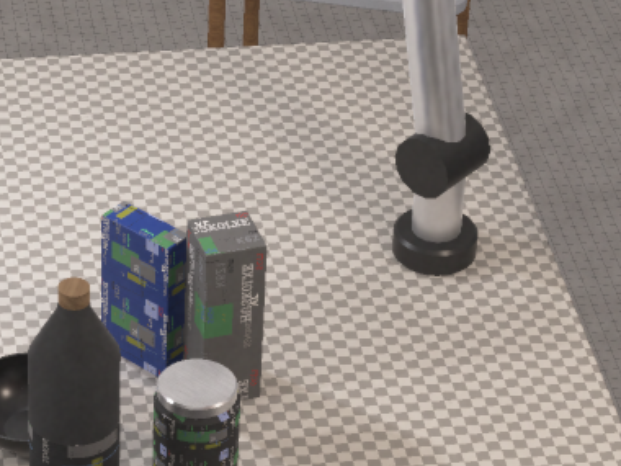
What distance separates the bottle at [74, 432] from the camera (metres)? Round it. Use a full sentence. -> The depth at the bottle at [74, 432] is 2.6 meters.
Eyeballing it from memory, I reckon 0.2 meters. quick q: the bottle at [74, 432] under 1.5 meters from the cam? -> no
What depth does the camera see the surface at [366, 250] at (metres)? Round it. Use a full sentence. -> The distance from the camera to the surface at [366, 250] is 3.2 meters.
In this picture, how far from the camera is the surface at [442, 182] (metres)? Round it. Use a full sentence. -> The camera sees the surface at [442, 182] at a depth of 3 meters.
